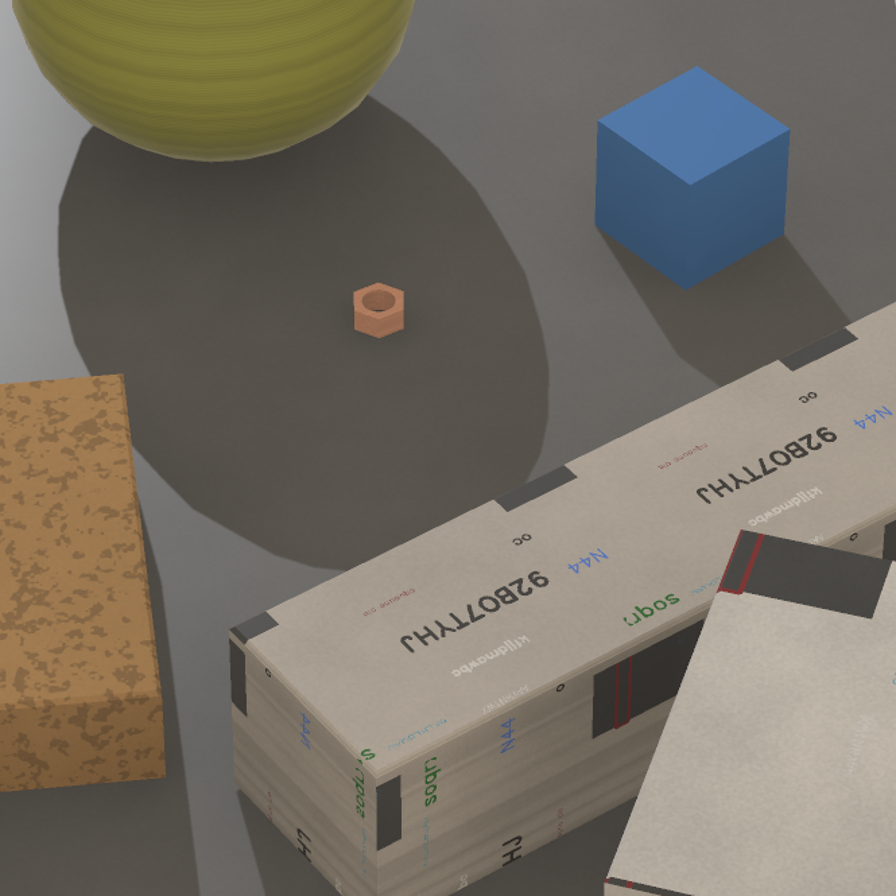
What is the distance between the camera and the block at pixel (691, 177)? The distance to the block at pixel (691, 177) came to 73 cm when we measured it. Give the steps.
Depth = 73.0 cm (as stated)
So the depth is 73.0 cm.
